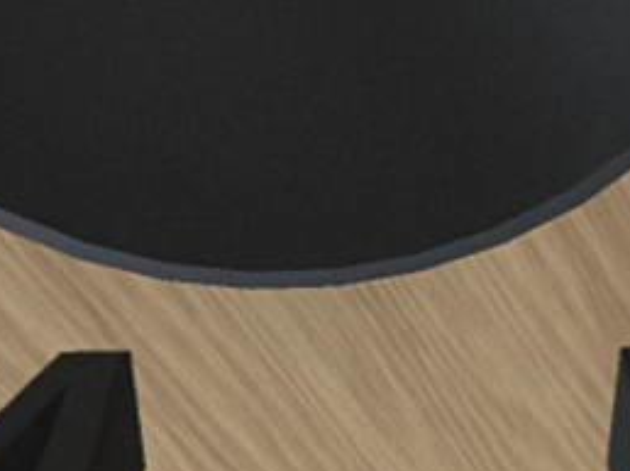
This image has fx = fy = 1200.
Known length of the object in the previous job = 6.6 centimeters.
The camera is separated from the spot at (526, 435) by 23 centimeters.
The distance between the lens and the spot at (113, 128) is 17 centimeters.
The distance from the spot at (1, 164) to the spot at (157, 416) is 8 centimeters.
